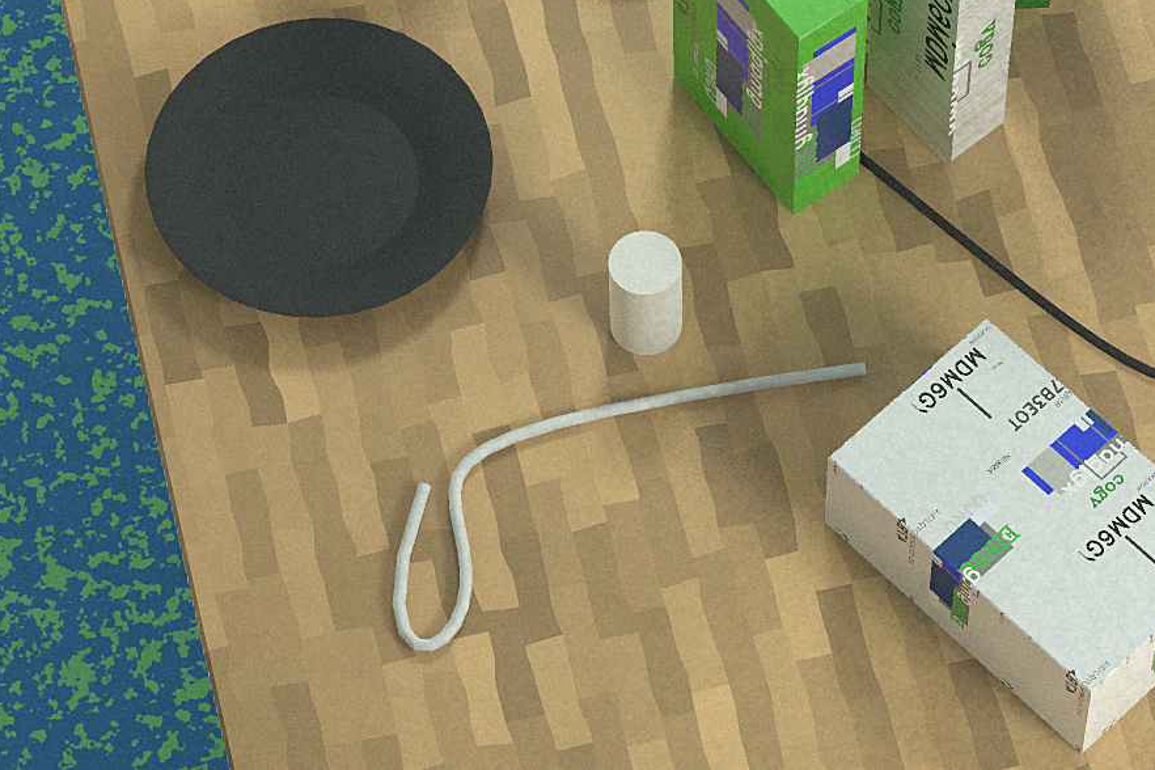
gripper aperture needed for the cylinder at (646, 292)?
Around 0.03 metres
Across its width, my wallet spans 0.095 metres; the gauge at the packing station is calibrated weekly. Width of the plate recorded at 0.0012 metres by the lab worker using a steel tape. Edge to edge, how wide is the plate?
About 0.17 metres, going by the photo. Is 0.0012 metres a typo?
